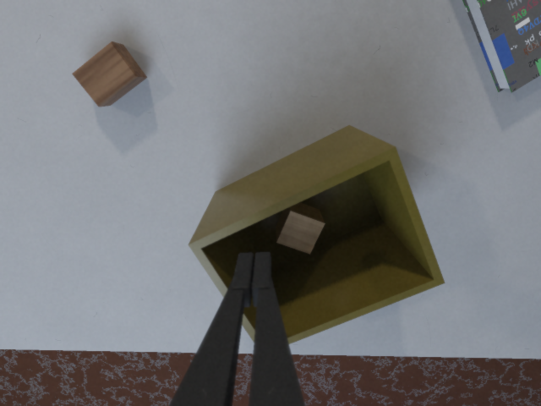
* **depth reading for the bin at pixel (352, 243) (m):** 0.23
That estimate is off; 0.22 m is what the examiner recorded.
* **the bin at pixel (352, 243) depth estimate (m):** 0.22
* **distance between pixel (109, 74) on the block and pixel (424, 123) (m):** 0.2
